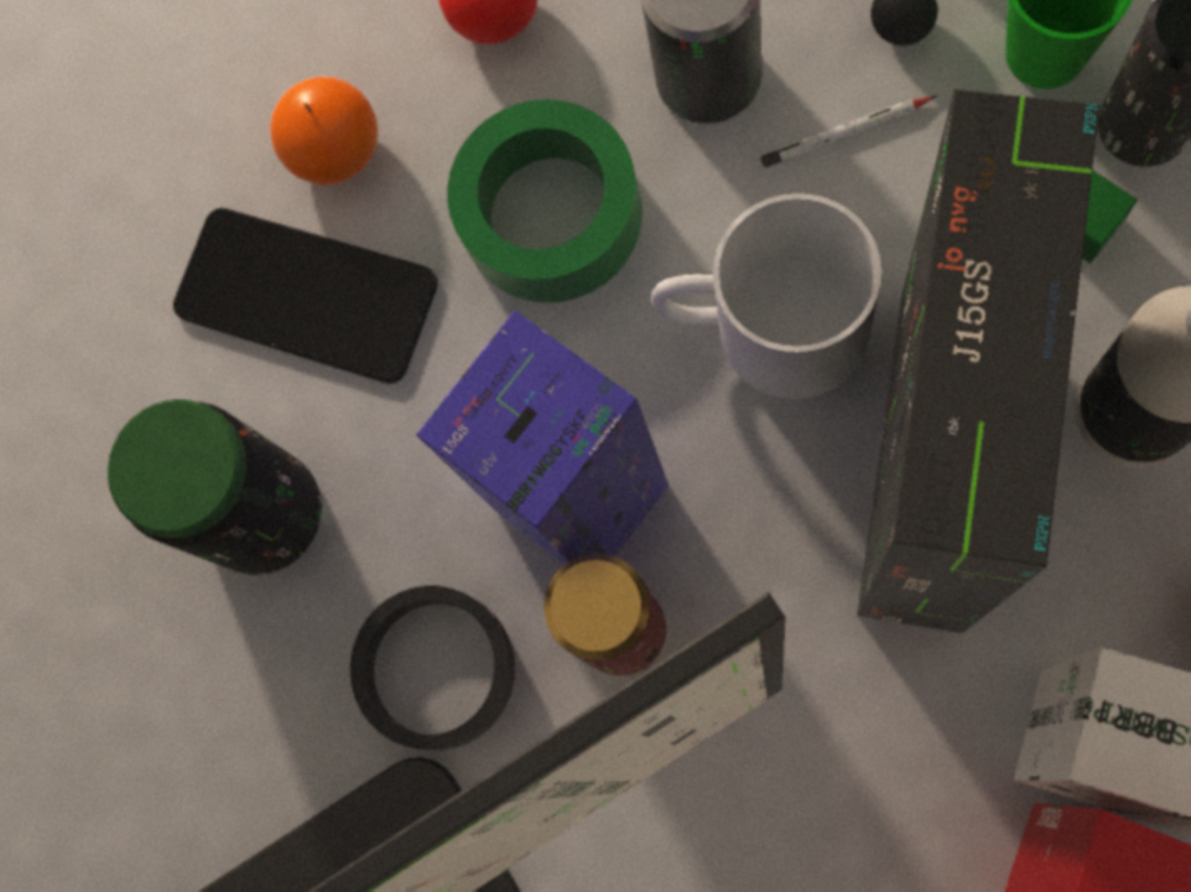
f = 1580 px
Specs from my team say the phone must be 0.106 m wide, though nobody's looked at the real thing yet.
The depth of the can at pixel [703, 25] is 0.86 m.
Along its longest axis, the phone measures 0.16 m.
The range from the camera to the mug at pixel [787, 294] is 0.938 m.
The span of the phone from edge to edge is 0.077 m.
